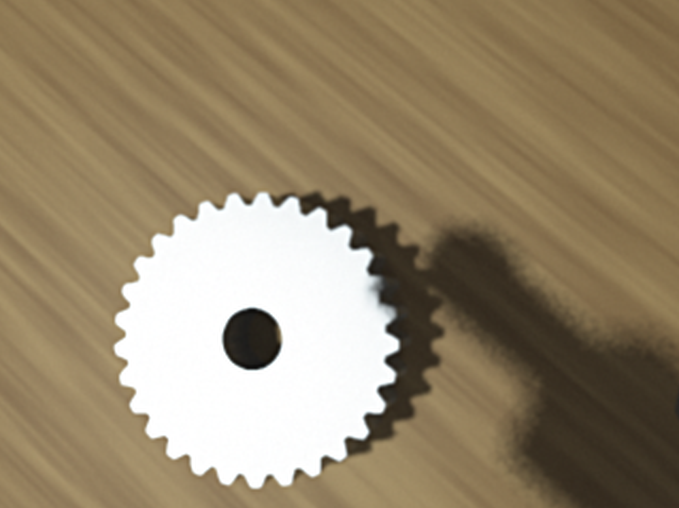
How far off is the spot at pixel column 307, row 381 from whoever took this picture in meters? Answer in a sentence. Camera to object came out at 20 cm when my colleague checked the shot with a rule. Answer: The distance from the camera to the spot at pixel column 307, row 381 is 0.2 m.
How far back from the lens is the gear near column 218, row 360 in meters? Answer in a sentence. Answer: The z-distance from the camera to the gear near column 218, row 360 is 0.204 m.
